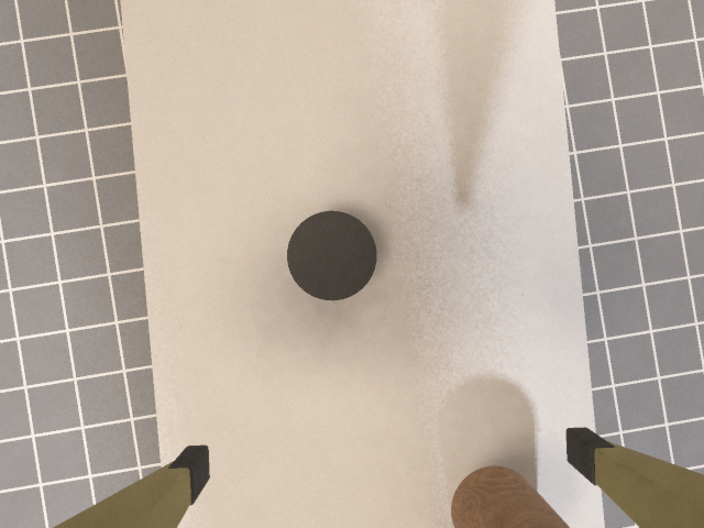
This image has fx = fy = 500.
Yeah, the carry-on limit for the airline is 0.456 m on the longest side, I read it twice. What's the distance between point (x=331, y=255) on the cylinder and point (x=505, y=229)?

0.091 m

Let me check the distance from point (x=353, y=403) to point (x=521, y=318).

0.092 m

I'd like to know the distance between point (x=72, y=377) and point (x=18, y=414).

0.03 m

